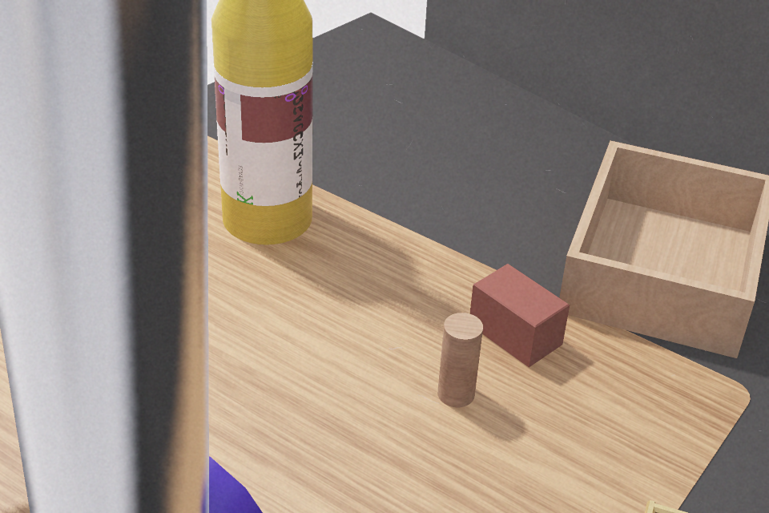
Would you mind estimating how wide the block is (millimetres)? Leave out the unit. 54
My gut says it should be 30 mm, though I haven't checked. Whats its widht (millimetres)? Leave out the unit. 54
